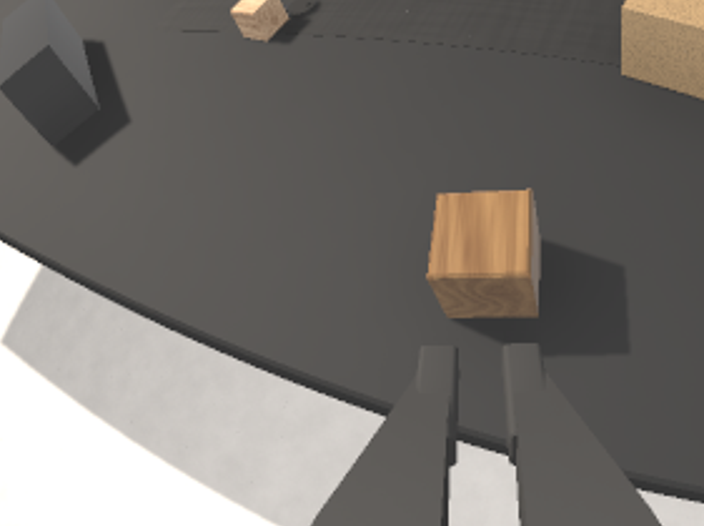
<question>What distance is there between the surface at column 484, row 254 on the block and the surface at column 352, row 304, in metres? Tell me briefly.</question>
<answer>Approximately 0.071 meters.</answer>
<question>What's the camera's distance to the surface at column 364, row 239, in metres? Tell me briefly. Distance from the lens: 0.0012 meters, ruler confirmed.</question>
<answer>0.0012 meters can't be right. It looks like about 0.258 meters.</answer>
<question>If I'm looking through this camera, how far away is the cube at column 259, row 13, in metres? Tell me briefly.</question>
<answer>0.35 meters or so.</answer>
